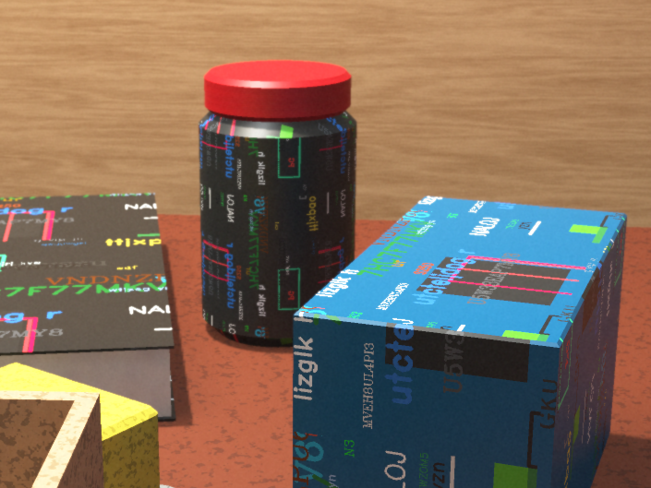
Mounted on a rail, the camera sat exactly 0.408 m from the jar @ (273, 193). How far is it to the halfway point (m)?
That would be 0.204 m.
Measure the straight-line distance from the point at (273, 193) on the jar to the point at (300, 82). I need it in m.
I get 0.034 m.
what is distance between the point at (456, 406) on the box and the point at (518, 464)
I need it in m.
I get 0.016 m.
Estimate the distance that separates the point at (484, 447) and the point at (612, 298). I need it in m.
0.085 m
